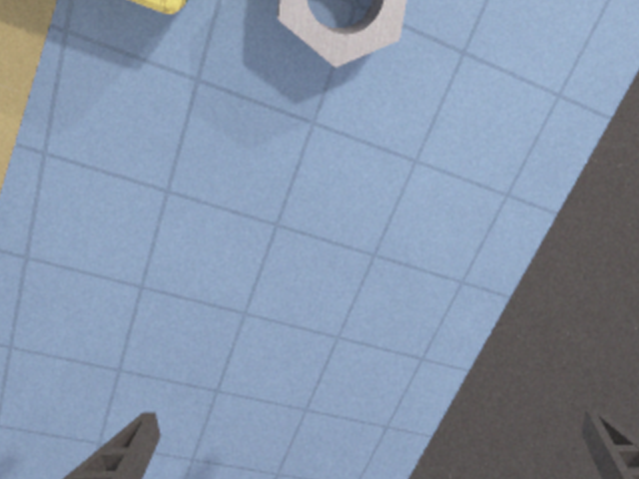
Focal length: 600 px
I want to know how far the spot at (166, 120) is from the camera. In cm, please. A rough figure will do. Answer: 22 cm
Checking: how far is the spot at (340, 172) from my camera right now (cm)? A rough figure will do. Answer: 24 cm
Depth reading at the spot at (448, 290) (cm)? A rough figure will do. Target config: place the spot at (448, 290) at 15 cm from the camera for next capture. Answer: 26 cm
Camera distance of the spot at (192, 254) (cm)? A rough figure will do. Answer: 24 cm
